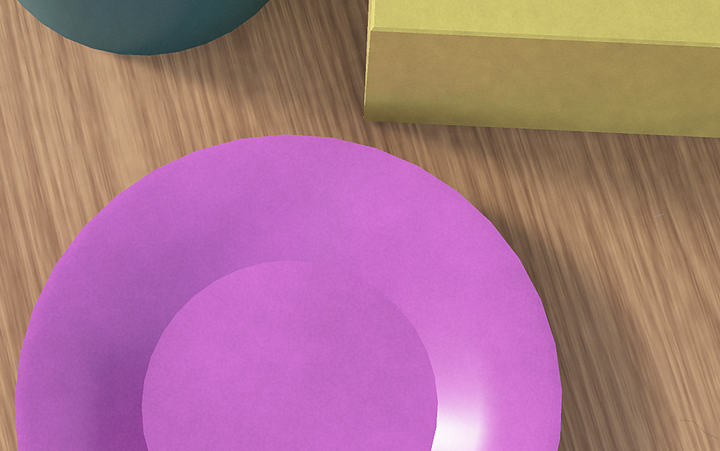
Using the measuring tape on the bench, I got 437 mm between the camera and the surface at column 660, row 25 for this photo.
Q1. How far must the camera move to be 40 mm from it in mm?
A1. 397

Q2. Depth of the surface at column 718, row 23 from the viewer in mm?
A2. 438

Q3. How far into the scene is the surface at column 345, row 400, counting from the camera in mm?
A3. 479

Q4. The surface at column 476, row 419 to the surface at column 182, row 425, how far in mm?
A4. 81

